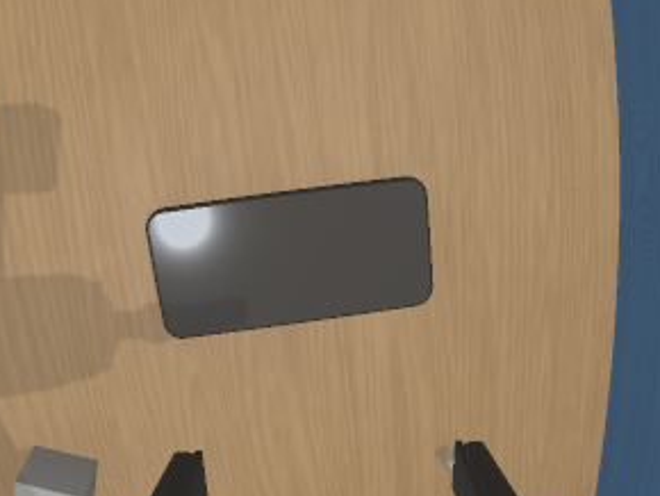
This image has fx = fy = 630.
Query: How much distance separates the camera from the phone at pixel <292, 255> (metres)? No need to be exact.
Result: 0.35 m.
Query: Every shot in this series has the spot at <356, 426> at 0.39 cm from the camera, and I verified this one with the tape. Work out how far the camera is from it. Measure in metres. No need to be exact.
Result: That 0.39 cm doesn't fit this picture. I'd estimate 0.39 m.
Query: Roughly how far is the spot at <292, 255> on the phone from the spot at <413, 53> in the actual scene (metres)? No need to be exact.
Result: 0.13 m.
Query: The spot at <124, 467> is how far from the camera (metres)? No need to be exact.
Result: 0.38 m.
